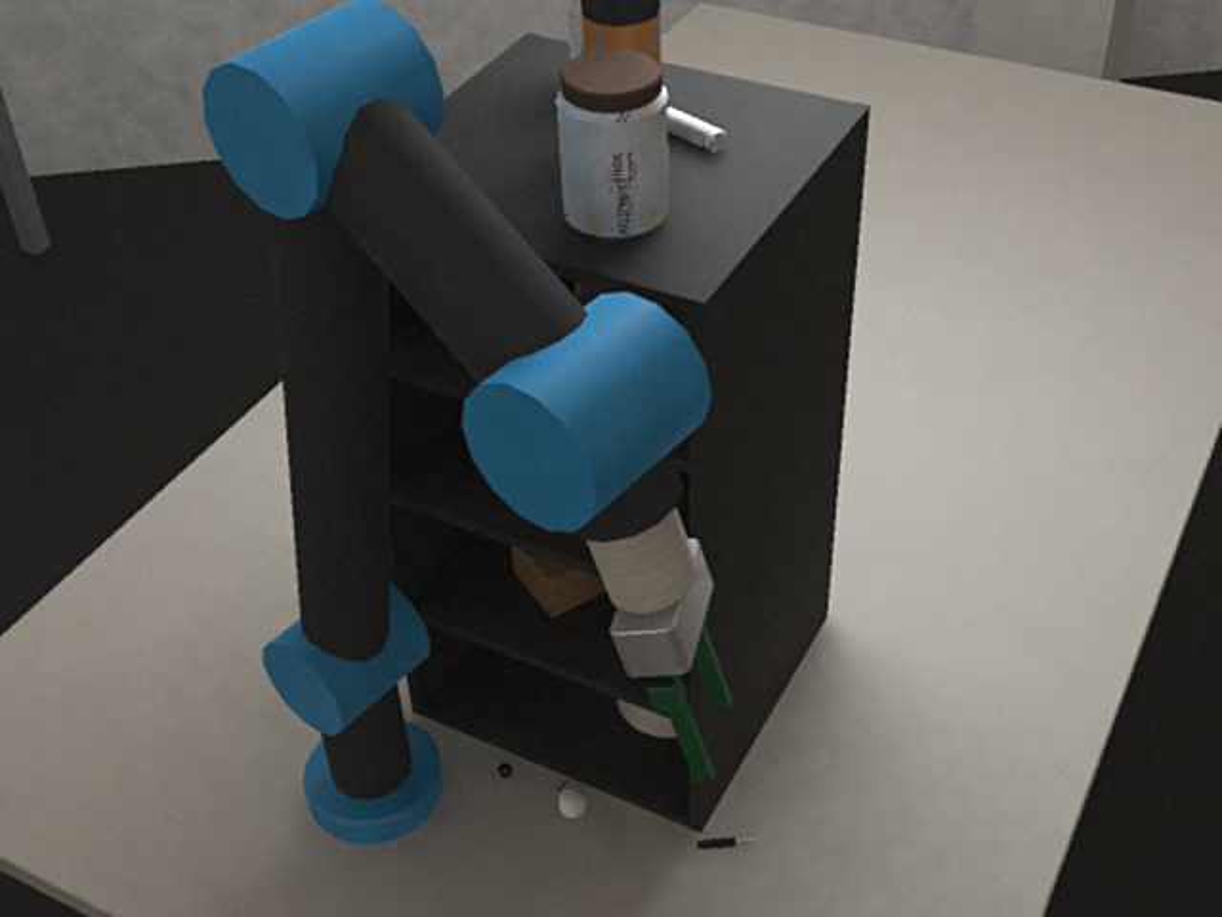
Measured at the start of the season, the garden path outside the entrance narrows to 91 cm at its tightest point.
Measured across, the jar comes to 7.6 cm.
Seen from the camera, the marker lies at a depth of 122.2 cm.
